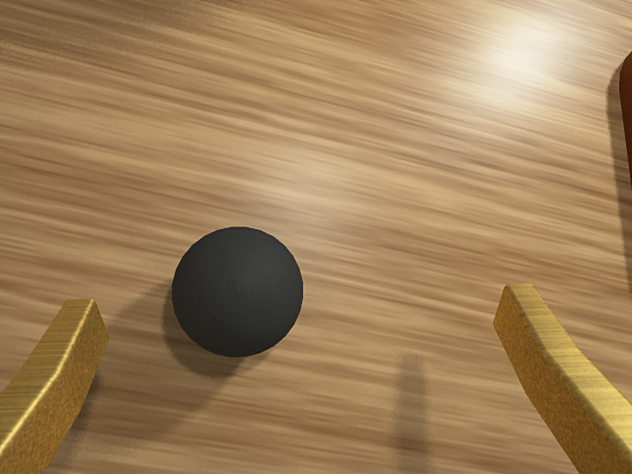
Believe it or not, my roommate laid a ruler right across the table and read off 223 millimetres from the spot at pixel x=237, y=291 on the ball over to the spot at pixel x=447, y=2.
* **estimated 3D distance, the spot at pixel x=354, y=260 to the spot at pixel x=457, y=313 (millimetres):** 64
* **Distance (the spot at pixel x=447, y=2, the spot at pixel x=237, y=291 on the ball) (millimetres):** 223
